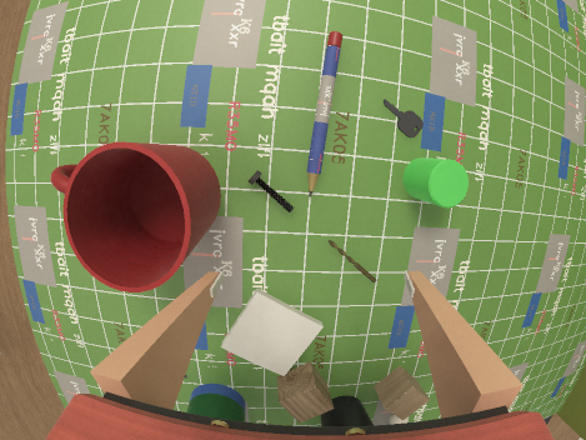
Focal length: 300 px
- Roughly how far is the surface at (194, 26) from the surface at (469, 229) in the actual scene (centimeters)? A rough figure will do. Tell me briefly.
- Estimated: 30 centimeters.
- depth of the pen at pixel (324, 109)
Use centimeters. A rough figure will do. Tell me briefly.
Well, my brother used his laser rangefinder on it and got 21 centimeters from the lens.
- According to the information above, 21 centimeters.
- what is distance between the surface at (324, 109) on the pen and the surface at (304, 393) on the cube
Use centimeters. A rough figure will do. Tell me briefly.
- Straight line: 23 centimeters.
